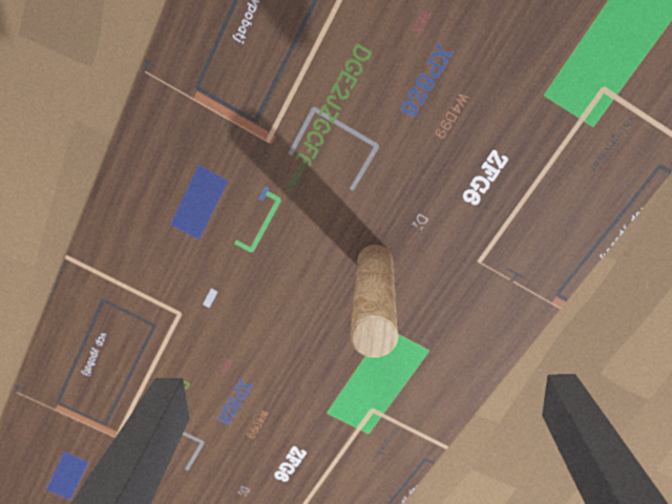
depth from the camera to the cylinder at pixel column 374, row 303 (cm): 21
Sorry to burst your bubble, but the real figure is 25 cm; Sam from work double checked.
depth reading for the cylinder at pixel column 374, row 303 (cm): 25
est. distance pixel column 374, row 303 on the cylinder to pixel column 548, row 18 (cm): 17
